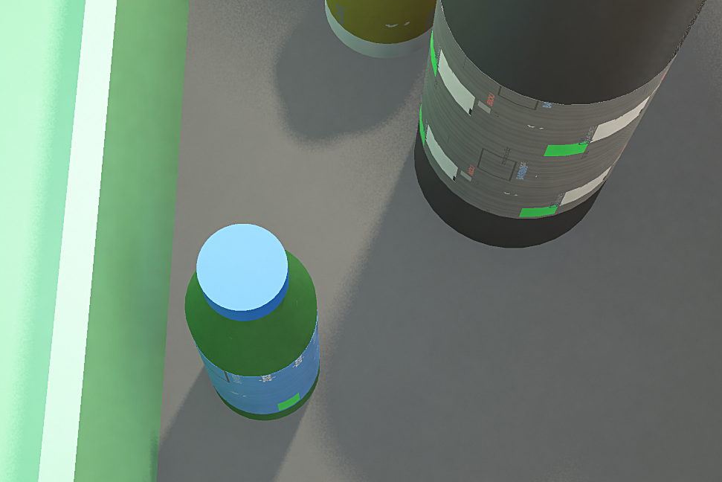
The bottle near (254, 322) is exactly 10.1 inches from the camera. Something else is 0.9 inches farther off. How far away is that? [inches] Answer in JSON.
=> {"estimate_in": 11}
